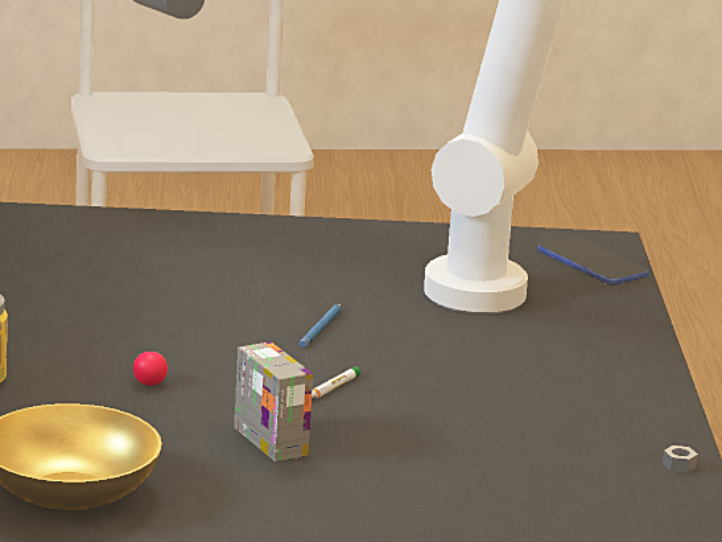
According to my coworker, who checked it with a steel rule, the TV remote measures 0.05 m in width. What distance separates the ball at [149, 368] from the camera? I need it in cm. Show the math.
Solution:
Real span ≈ 3.8 cm
Edge pixels: (133, 368), (166, 368)
Apparent span = 166 − 133 = 33 px
Focal length ≈ 2580 px
Distance from the camera = focal length × real span ÷ apparent span = 2580 × 3.8 ÷ 33 = 297.1 cm
